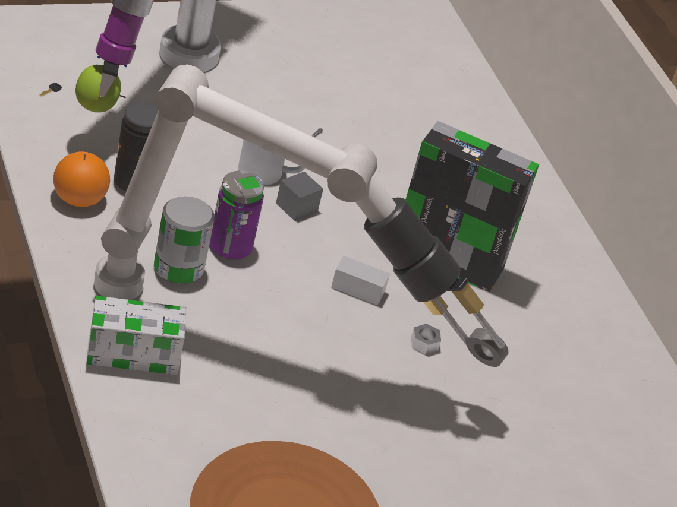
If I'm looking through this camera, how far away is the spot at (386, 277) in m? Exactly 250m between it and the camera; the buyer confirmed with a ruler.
It looks closer to 2.61m, so I'd double-check that 250m.
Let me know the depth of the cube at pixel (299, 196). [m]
2.7m.
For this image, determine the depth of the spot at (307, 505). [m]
2.29m.
